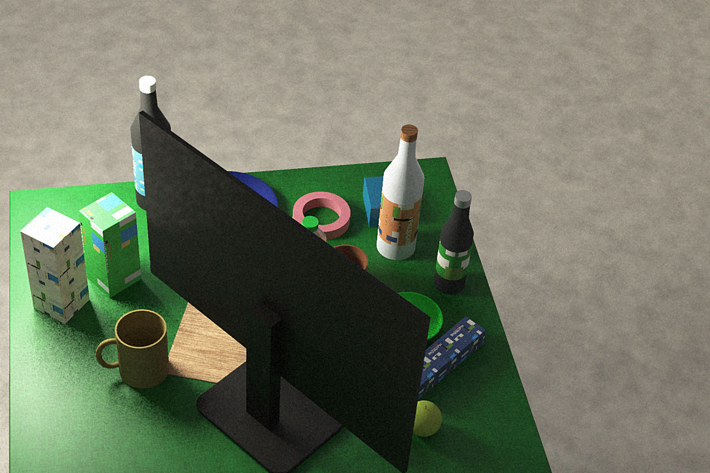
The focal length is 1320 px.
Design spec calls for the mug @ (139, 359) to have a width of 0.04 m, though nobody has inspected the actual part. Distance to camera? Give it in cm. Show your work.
Real size ≈ 11.9 cm
Edges: (114, 328), (169, 369)
Size in pixels = √((169 − 114)² + (369 − 328)²) = 69 px
Distance = focal length × real size / size in pixels = 1320 × 11.9 / 69 = 227.7 cm
